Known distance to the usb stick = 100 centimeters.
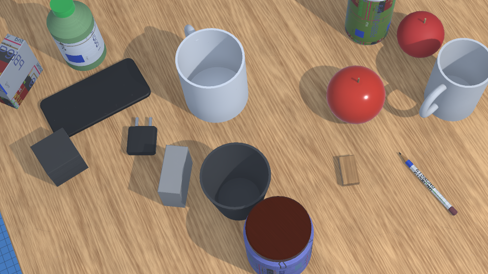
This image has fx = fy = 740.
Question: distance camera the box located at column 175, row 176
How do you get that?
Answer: Physical span ~ 8.1 cm
Endpoints: (170, 206), (180, 146)
Span in pixels = sqrt((180 - 170)**2 + (206 - 146)**2) = 61 px
Depth = focal length * physical span / span in pixels = 740 * 8.1 / 61 = 98.3 cm
